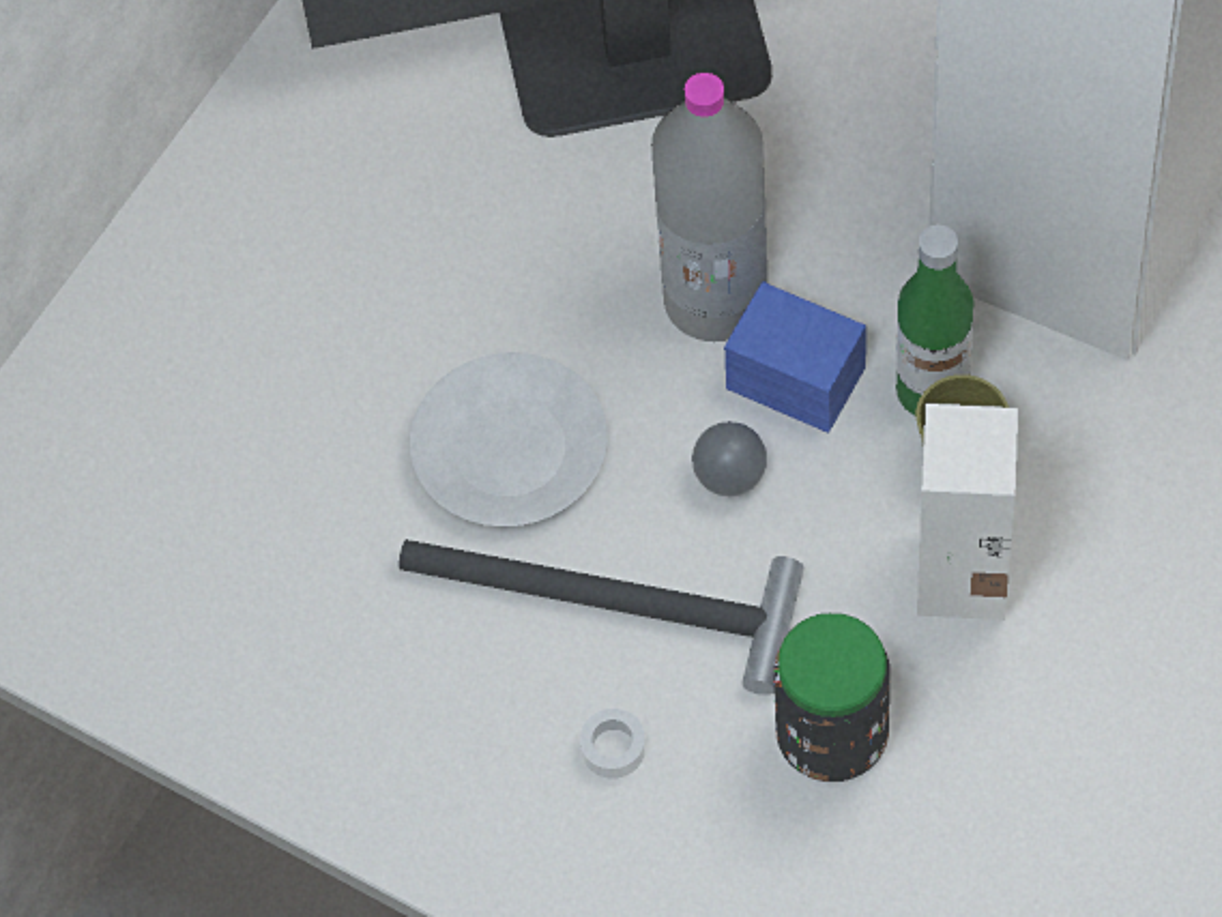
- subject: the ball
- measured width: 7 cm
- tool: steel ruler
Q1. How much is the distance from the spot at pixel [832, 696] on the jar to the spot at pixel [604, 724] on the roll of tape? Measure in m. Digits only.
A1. 0.26

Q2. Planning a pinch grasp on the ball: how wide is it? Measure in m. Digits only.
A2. 0.07

